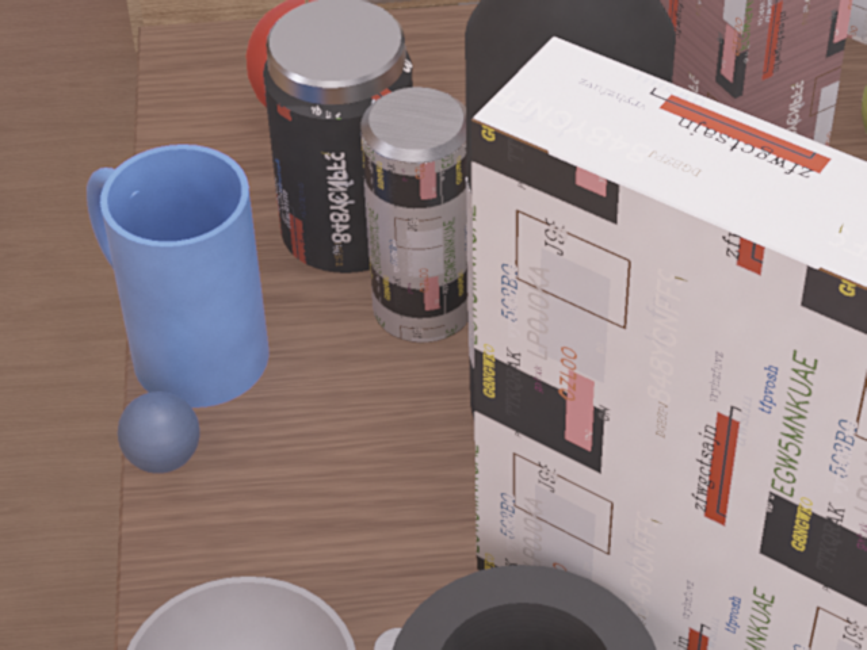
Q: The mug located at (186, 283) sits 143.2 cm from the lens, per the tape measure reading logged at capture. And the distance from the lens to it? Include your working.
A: Depth ~ 143.2 cm (your figure)
No estimate is needed, so the answer is 143.2 cm.
